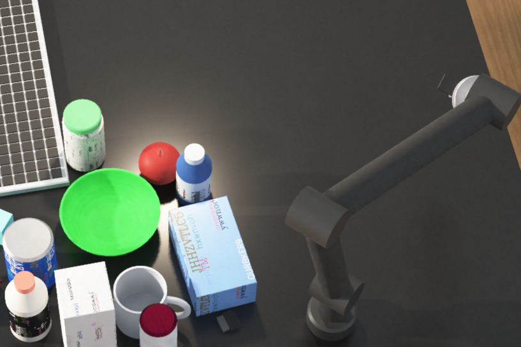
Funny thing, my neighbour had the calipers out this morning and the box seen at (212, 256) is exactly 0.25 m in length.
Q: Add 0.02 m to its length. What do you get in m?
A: 0.27 m
